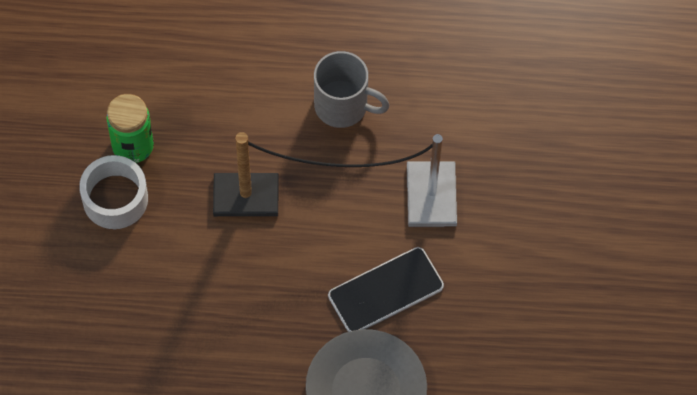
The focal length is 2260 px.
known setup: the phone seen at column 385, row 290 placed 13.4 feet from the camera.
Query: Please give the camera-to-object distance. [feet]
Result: It's 13.4 feet, as stated.
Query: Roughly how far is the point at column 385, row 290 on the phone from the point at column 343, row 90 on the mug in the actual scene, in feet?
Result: I get 1.4 feet.
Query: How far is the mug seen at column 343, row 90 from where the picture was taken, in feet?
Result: 14 feet from the camera.
